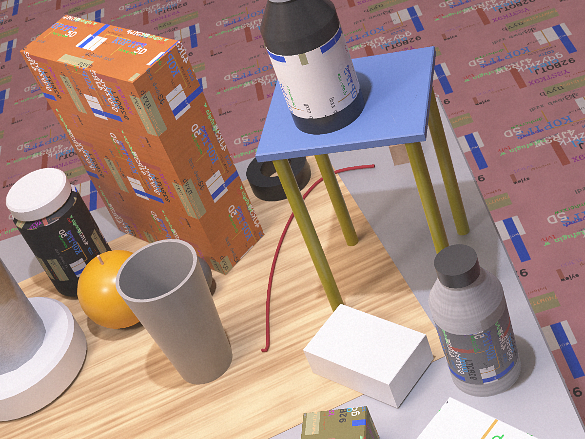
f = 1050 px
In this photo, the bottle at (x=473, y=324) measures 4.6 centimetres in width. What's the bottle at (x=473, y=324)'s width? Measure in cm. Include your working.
Real size = 4.6 cm (your figure)
No estimate is needed, so the answer is 4.6 cm.
